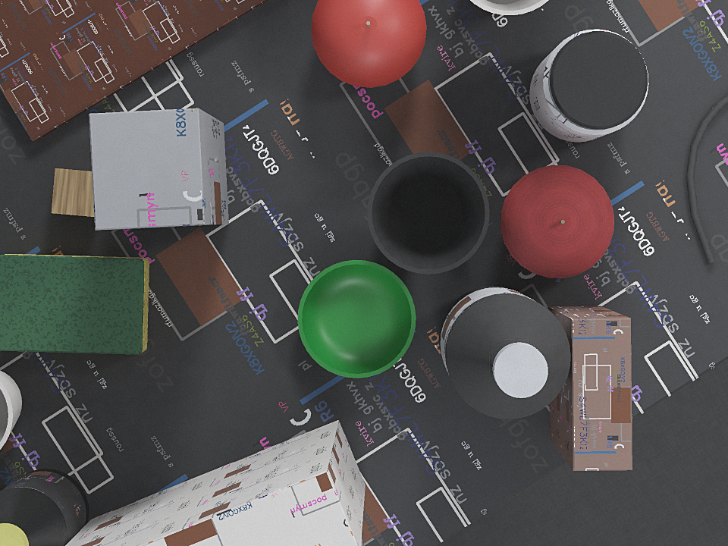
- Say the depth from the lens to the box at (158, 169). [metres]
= 1.251
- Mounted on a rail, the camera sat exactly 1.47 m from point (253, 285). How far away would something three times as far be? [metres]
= 4.41
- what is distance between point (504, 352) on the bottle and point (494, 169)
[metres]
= 0.325
